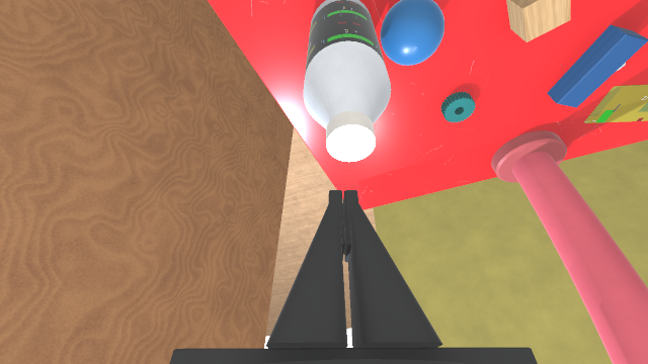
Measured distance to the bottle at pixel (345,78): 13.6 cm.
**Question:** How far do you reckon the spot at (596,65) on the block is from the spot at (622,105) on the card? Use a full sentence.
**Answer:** Between the spot at (596,65) on the block and the spot at (622,105) on the card, the distance is 9.3 cm.

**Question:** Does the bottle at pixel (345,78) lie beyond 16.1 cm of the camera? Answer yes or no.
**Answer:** No.

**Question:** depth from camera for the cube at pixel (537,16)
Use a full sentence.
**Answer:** Along the camera's viewing axis, the cube at pixel (537,16) is 18.8 cm out.

